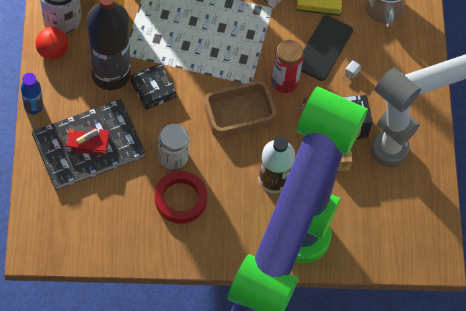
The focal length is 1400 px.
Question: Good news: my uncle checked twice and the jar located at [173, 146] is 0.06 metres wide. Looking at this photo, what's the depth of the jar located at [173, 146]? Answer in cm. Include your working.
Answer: True size ≈ 6.0 cm (from the question)
Edge pixels: (158, 146), (188, 146)
Size in pixels = 188 − 158 = 30 px
Distance from the camera = focal length × true size / size in pixels = 1400 × 6.0 / 30 = 280.0 cm
